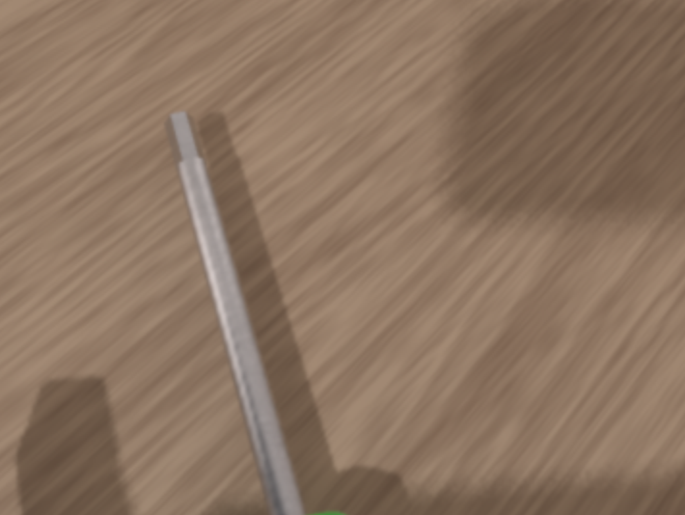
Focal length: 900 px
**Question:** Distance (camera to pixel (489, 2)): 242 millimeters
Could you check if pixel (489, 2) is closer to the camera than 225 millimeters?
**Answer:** no

